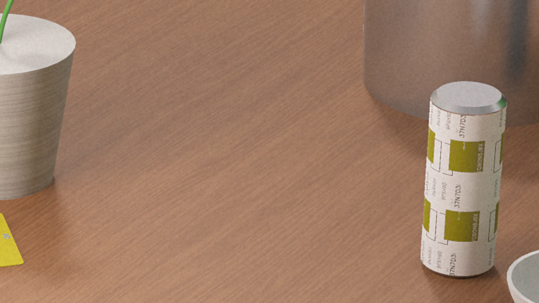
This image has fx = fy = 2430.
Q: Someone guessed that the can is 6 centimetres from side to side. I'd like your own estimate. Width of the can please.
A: 5 centimetres
